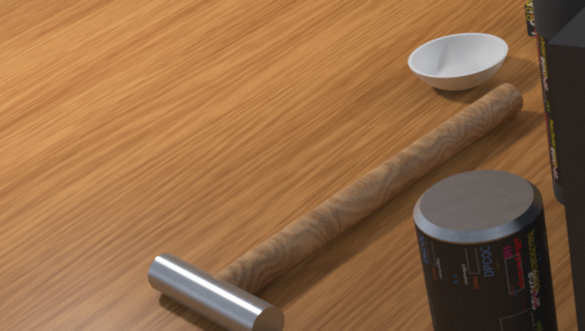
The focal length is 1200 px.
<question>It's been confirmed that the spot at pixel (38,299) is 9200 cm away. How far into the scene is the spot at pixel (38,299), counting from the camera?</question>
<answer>About 84.5 cm, going by the photo. Is 9200 cm a typo?</answer>
